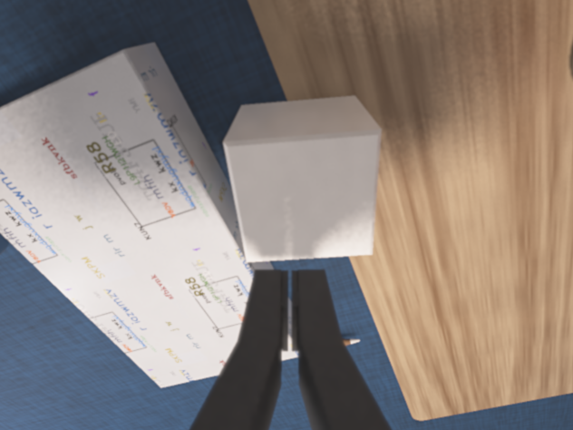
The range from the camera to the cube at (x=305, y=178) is 12.1 centimeters.
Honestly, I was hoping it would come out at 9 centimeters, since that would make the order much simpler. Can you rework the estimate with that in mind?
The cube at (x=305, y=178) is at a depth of 12.1 centimeters.
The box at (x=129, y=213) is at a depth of 15.7 centimeters.
